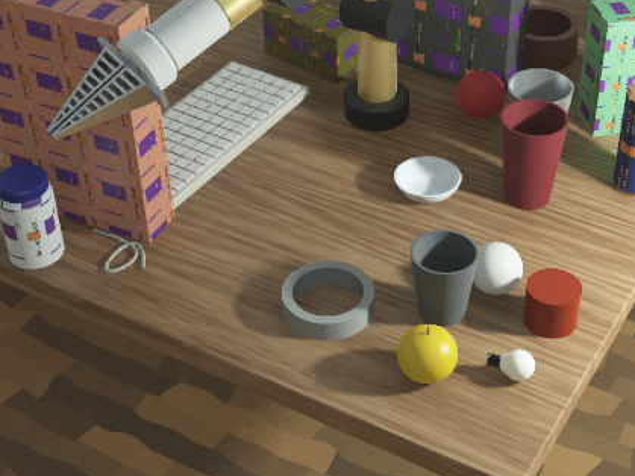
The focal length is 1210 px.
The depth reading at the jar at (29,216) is 1301 mm.
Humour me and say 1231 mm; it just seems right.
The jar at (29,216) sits 1301 mm from the camera.
